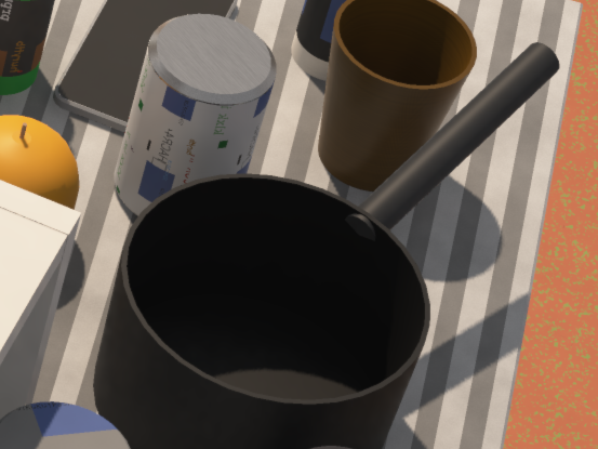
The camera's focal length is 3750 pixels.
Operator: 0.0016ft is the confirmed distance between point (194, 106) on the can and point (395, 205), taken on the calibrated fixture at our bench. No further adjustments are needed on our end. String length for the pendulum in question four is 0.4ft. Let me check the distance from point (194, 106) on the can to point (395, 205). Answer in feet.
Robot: Roughly 0.4ft. The 0.0016ft figure must have the wrong number or unit.
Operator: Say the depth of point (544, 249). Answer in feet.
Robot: 11.7ft
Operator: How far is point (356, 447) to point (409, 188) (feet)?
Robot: 0.5ft
